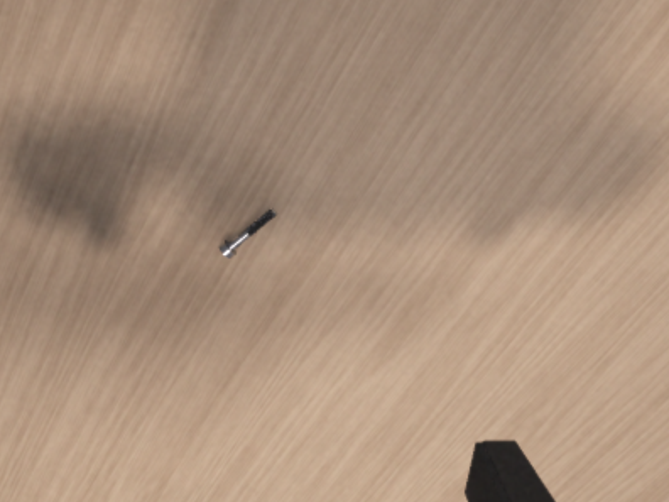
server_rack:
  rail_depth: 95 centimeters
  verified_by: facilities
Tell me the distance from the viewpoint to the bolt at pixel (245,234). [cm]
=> 18.3 centimeters
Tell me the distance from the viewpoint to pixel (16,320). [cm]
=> 19.1 centimeters
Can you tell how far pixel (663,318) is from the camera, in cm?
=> 21.6 centimeters
